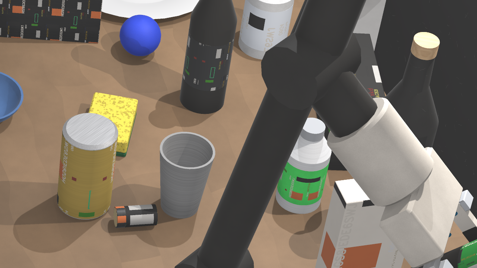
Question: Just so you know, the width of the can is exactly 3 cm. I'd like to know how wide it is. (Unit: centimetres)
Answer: 3 cm

